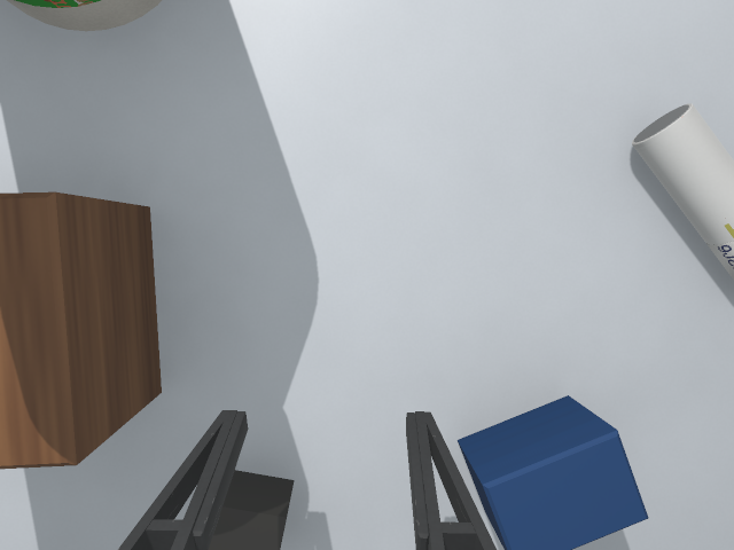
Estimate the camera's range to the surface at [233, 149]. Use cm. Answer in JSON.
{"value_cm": 15.1}
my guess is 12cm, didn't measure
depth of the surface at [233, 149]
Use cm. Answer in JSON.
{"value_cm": 15.1}
